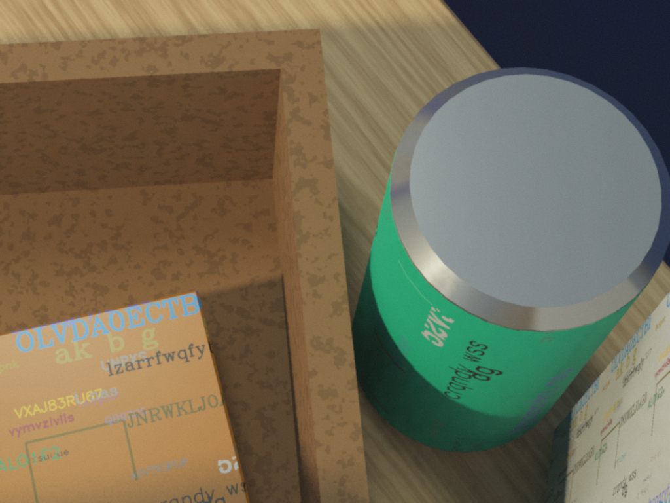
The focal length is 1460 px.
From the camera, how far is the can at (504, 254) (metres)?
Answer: 0.325 m
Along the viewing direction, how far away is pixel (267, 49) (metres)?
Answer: 0.393 m
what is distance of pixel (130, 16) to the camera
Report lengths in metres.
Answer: 0.479 m
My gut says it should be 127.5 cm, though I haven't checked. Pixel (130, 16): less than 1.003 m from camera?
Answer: yes
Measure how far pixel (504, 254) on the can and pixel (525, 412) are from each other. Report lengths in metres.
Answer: 0.083 m
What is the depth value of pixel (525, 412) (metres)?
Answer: 0.394 m
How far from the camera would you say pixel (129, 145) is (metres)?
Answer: 0.425 m
